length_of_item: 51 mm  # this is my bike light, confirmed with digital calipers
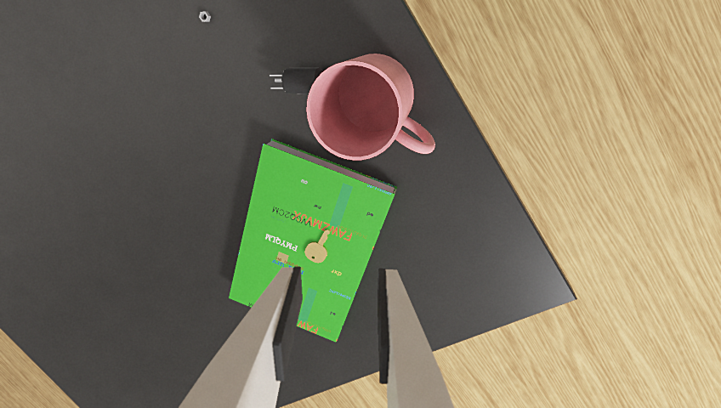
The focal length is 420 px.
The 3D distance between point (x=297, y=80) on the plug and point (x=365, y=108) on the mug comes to 76 mm.
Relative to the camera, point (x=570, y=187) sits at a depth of 1277 mm.
